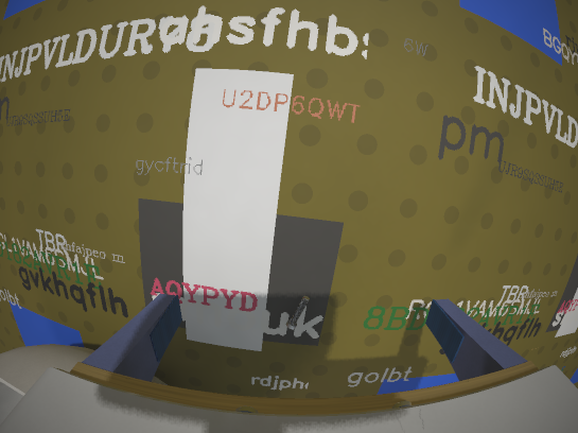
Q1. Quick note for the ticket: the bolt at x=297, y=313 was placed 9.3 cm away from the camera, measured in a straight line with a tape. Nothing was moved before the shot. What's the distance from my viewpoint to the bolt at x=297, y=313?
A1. 9.3 cm

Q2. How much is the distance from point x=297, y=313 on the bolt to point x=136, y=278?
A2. approx. 6.1 cm

